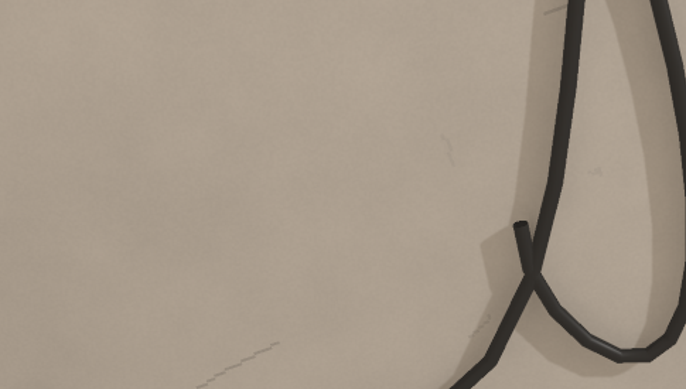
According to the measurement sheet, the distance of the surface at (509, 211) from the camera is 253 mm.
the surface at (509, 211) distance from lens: 253 mm.
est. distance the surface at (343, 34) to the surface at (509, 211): 56 mm.
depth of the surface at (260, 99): 245 mm.
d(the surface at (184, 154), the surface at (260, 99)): 22 mm.
